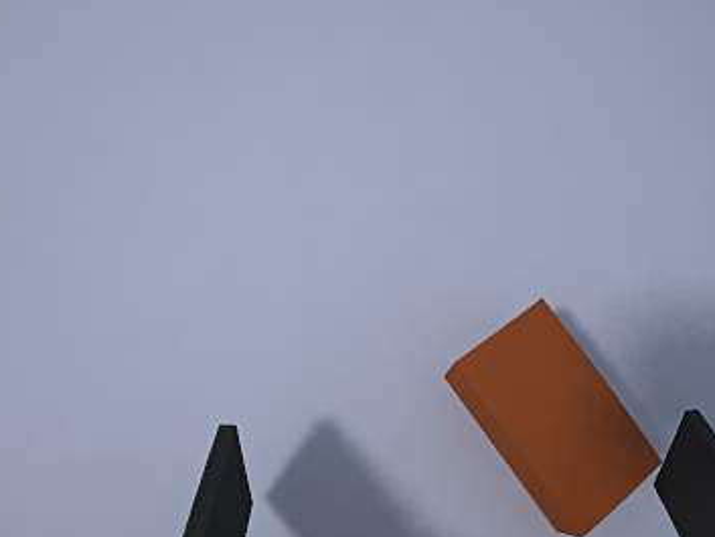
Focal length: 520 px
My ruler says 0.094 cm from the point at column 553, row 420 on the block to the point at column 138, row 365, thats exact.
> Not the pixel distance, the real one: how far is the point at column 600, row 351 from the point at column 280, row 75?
0.118 m.
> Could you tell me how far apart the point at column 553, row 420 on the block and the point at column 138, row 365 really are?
Roughly 0.094 m. The 0.094 cm figure must have the wrong number or unit.
